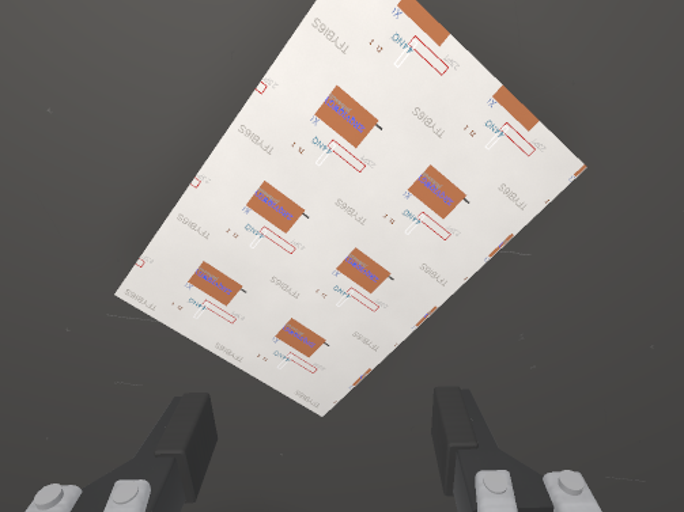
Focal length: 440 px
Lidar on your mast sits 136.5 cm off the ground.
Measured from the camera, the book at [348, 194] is 24.9 cm away.
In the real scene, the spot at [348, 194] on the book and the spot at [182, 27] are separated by 13.2 cm, point to point.
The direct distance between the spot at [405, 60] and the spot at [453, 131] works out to 4.5 cm.
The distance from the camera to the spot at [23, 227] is 30.5 cm.
